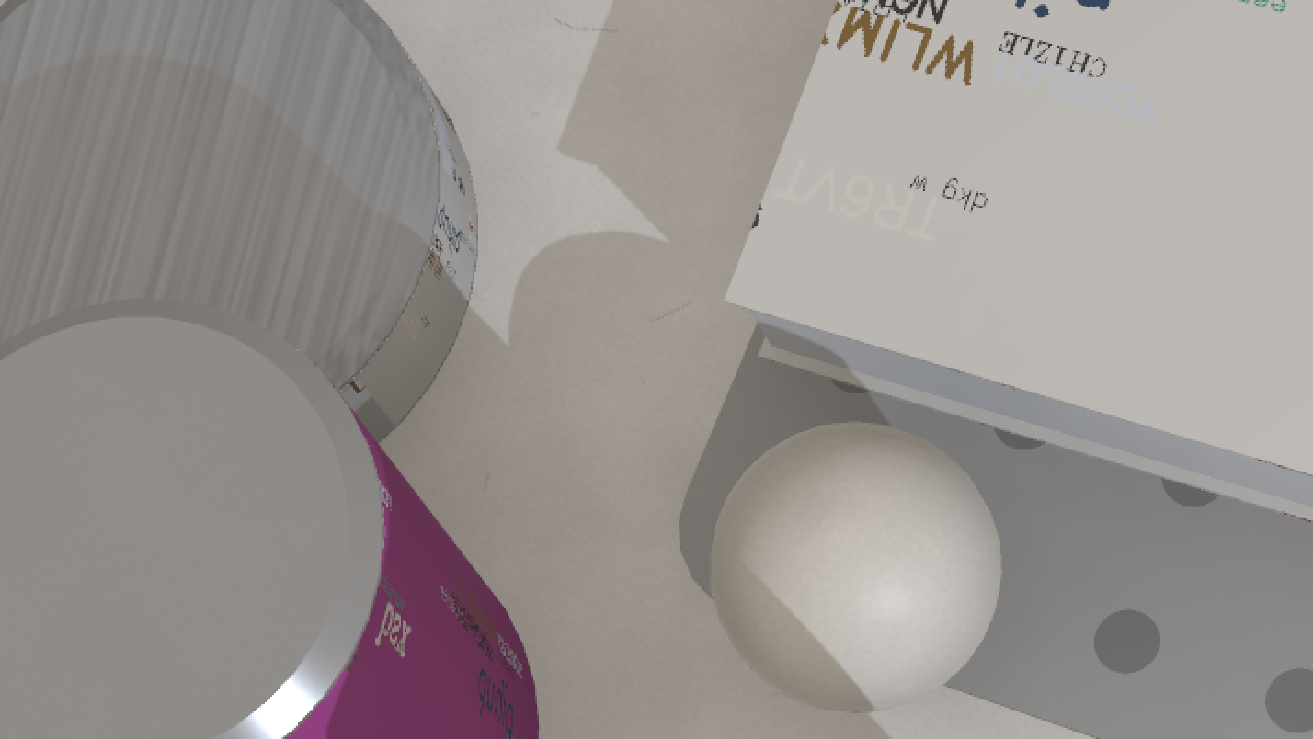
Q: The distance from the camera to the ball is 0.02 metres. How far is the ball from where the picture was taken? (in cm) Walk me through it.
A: 0.02 metres can't be right, so I'll go by the picture.
Actual size ≈ 4.2 cm
Edge pixels: (712, 543), (997, 590)
Size in the image = sqrt((997 - 712)^2 + (590 - 543)^2) = 289 px
Focal length ≈ 8960 px
Depth = focal length * actual size / size in the image = 8960 * 4.2 / 289 = 130.2 cm
